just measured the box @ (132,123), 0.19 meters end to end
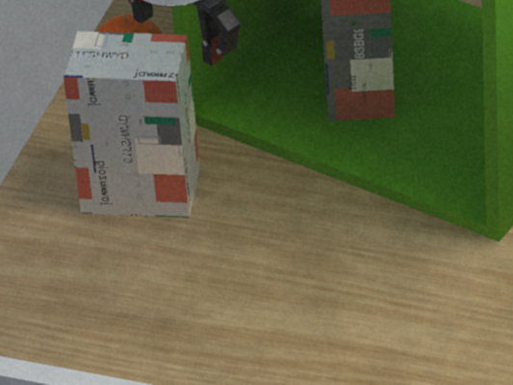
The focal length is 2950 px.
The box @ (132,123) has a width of 0.12 meters.
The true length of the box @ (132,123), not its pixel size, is 0.19 meters.
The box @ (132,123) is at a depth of 2.88 meters.
